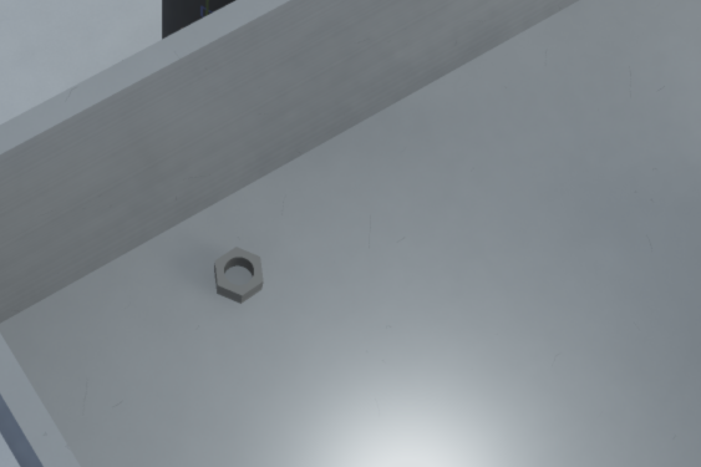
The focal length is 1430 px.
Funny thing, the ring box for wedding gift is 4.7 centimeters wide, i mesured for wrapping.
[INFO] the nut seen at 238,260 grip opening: 1.6 centimeters
